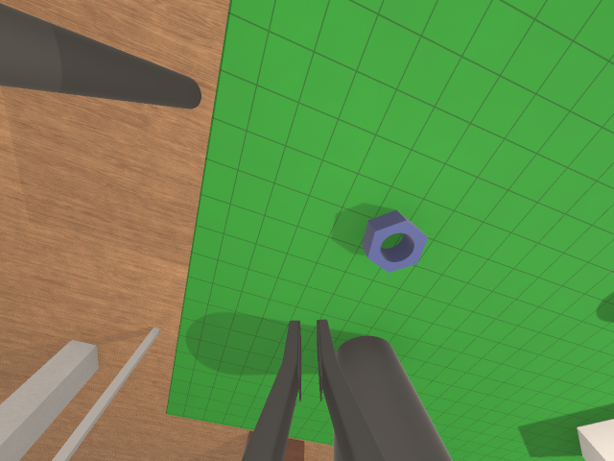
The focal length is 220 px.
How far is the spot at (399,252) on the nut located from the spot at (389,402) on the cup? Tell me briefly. I'd say 11.4 cm.
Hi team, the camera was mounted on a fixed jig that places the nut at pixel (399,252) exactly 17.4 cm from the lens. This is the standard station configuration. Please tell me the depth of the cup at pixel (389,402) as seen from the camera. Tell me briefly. 16.7 cm.
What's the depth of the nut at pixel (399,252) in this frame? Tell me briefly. The answer is 17.4 cm.
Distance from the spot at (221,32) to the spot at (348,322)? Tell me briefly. It comes to 82.9 cm.
